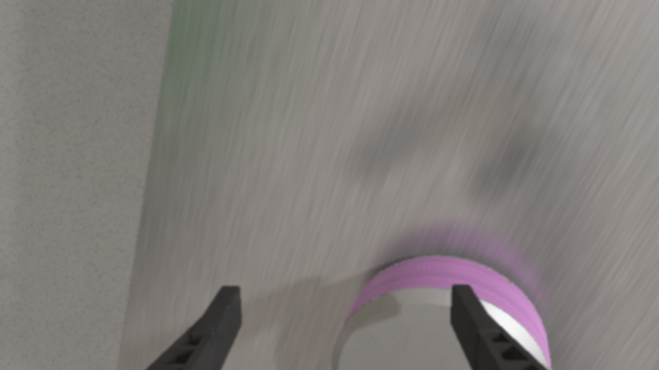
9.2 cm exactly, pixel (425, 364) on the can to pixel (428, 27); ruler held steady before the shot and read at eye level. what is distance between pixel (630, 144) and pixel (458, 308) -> It comes to 6.8 cm.
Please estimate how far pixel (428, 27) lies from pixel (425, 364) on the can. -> It's 9.2 cm.
